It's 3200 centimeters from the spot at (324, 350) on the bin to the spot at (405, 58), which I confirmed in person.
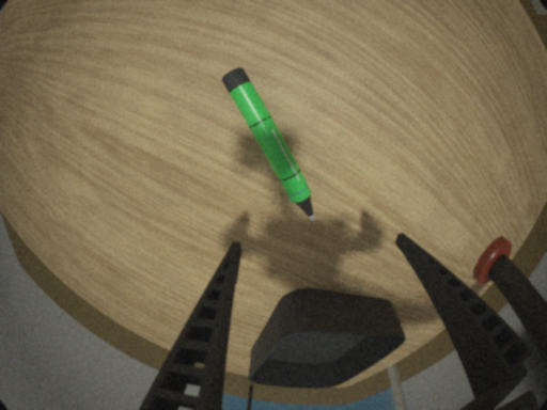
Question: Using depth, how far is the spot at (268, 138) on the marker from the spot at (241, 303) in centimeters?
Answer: 20.9 centimeters.

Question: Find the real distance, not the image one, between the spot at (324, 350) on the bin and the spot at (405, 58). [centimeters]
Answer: I think there's been a mix-up: it looks like 42.5 centimeters, not 3200 centimeters.

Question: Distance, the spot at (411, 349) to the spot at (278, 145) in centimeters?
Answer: 53.5 centimeters.

